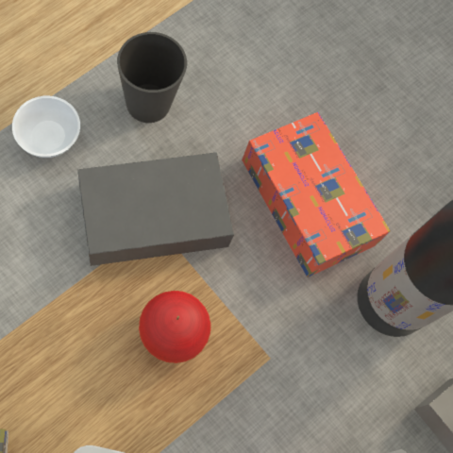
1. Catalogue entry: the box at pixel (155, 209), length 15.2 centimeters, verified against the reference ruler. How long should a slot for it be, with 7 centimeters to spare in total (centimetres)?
22.2
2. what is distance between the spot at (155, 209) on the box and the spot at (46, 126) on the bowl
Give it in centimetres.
17.2
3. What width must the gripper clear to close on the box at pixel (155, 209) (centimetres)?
10.3
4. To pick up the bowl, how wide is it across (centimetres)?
7.5
